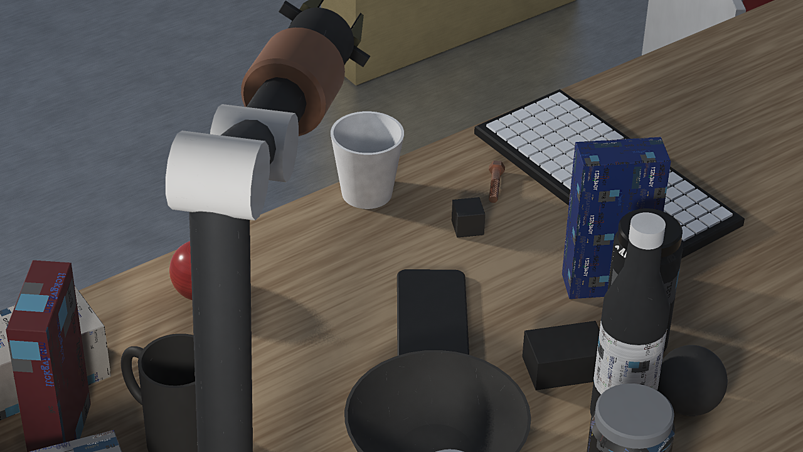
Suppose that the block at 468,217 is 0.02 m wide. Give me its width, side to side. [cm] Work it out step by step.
Actual size = 2.0 cm (your figure)
Answer: 2.0 cm
